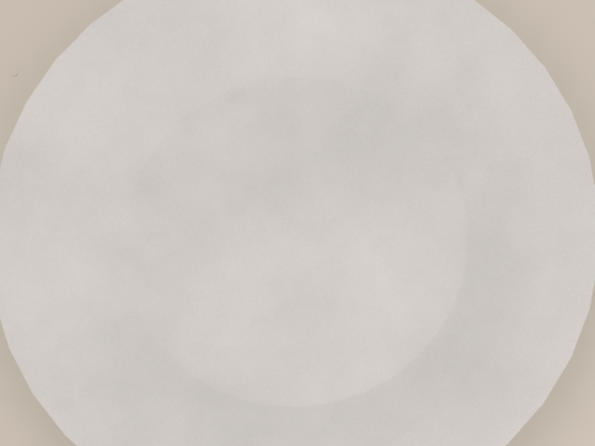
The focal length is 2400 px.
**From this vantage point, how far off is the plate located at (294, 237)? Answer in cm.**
Close to 88.9 centimetres.

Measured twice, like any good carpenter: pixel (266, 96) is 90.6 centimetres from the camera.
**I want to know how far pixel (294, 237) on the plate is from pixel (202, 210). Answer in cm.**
I get 3.6 centimetres.

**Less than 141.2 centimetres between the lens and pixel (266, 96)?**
yes

